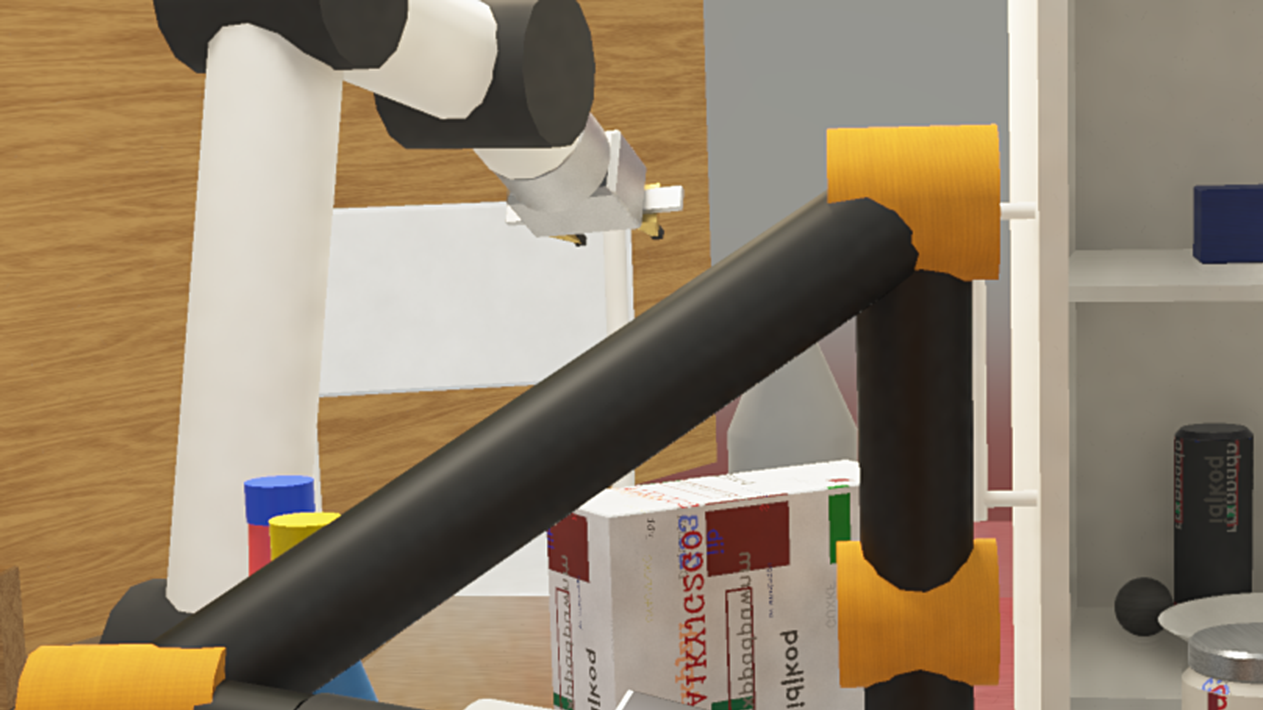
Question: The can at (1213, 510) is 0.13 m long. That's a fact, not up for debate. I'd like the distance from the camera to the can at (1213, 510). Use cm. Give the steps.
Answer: True size = 13.0 cm (your figure)
Opposite edges: (1213, 424), (1213, 596)
Size in the image = 596 − 424 = 172 px
Focal length ≈ 2690 px
Distance from the camera = focal length × true size ÷ size in the image = 2690 × 13.0 ÷ 172 = 203.3 cm
